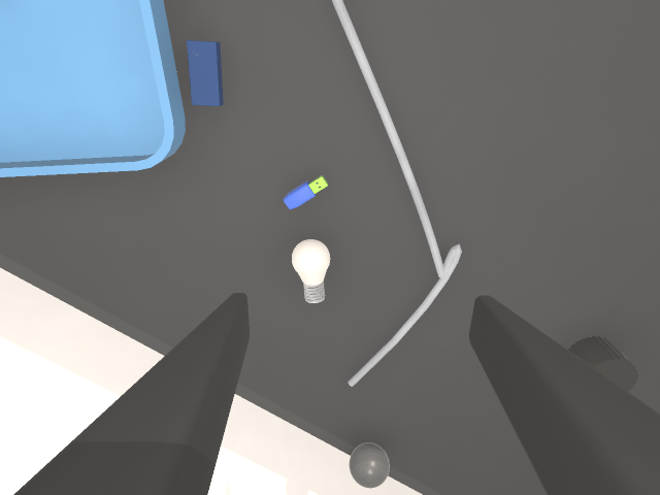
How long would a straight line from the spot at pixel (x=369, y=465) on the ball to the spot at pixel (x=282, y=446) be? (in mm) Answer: I get 433 mm.
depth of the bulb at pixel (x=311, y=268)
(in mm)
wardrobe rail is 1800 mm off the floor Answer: The depth is 310 mm.
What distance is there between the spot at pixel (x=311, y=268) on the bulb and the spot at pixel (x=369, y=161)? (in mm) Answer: About 90 mm, straight-line.
